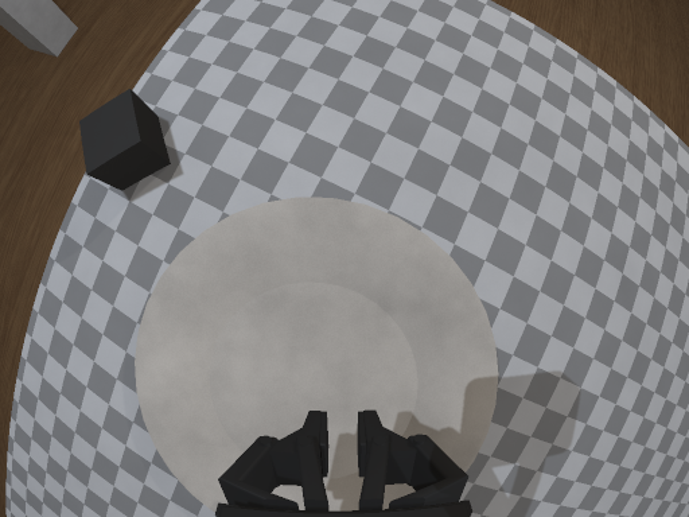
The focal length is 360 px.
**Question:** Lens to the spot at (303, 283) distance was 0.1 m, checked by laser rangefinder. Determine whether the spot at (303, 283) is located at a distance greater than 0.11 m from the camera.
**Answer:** no

